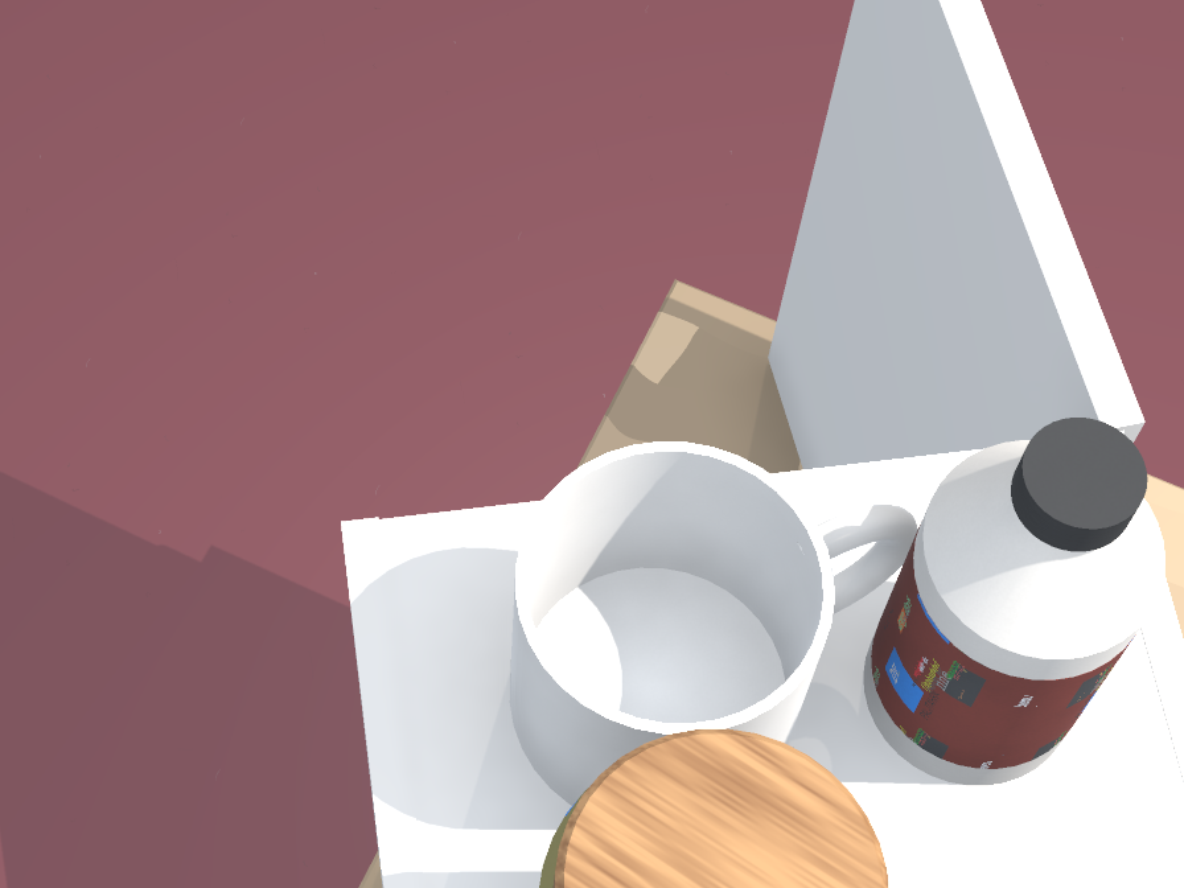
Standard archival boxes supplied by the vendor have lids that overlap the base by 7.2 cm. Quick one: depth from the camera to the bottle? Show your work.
Real size ≈ 6.1 cm
Edges: (917, 532), (1115, 664)
Apparent size = √((1115 − 917)² + (664 − 532)²) = 238 px
Focal length ≈ 2290 px
Depth = focal length × real size ÷ apparent size = 2290 × 6.1 ÷ 238 = 58.7 cm
